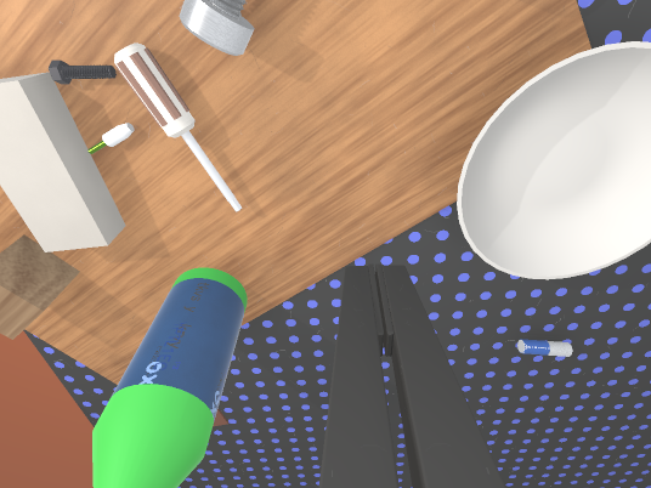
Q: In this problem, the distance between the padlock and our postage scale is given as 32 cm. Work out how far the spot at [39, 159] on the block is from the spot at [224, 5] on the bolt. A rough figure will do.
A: Around 16 cm, point to point.
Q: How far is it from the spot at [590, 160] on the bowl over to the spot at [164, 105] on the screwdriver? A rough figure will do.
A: Close to 30 cm.
